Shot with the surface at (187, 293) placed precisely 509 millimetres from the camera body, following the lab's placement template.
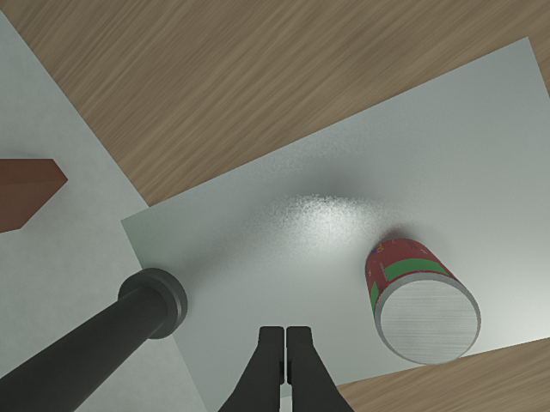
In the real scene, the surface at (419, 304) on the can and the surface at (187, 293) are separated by 360 millimetres, point to point.
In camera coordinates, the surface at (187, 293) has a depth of 509 millimetres.
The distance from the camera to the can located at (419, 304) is 293 millimetres.
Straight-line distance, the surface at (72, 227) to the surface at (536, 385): 2236 millimetres.
